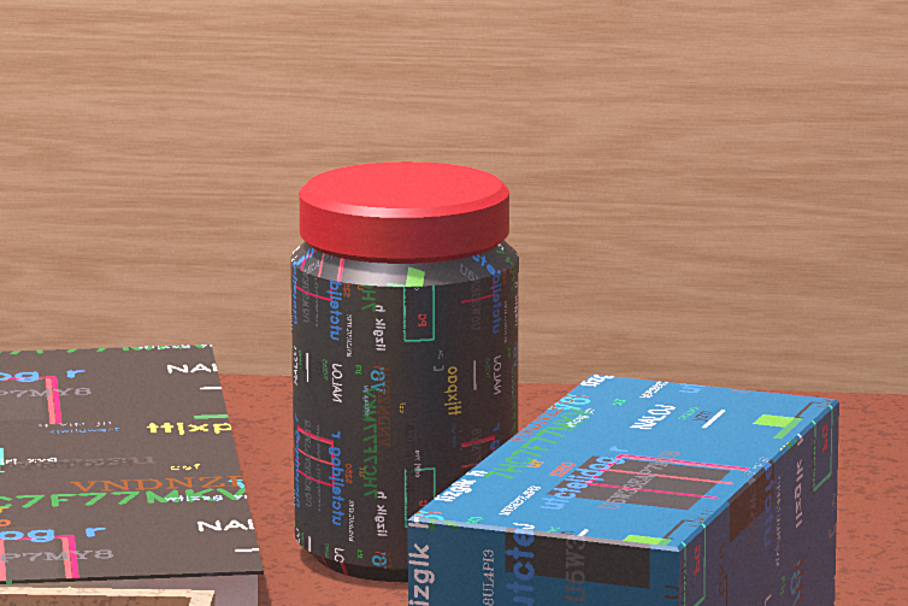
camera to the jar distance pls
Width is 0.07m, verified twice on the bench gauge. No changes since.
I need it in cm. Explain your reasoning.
True size = 7.0 cm (your figure)
Opposite edges: (293, 371), (518, 371)
Size in the image = 518 - 293 = 225 px
Focal length: about 4630 px
Distance = focal length * true size / size in the image = 4630 * 7.0 / 225 = 144.0 cm
